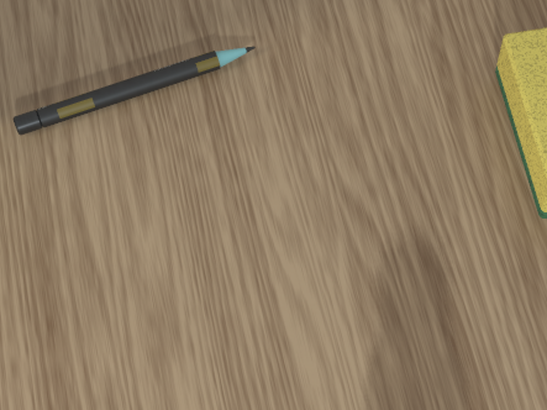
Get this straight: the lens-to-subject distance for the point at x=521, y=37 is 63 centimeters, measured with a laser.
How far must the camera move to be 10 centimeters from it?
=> Going by the figure you gave, it's 53 centimeters.
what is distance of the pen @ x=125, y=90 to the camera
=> 65.3 centimeters from the camera.
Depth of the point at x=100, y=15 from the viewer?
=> The camera is 69.1 centimeters from the point at x=100, y=15.
